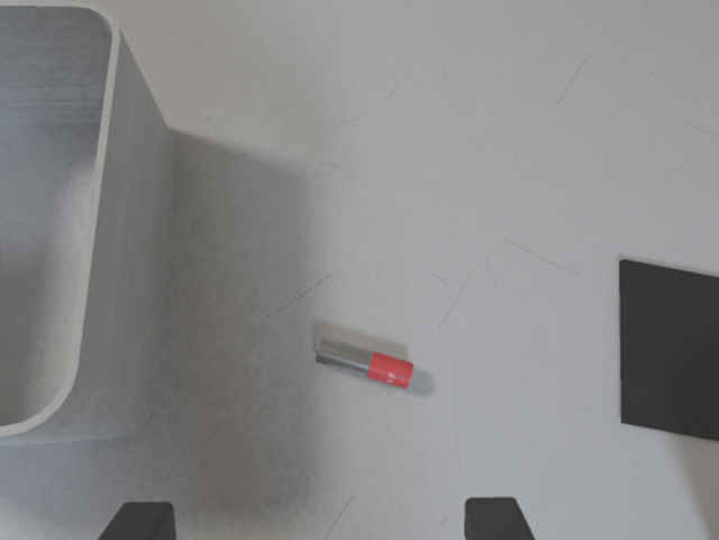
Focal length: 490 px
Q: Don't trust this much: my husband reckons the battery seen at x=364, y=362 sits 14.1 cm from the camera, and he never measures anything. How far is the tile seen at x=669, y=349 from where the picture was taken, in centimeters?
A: 27.7
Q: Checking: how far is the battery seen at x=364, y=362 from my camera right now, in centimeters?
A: 25.2
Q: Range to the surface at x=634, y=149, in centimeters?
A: 32.6
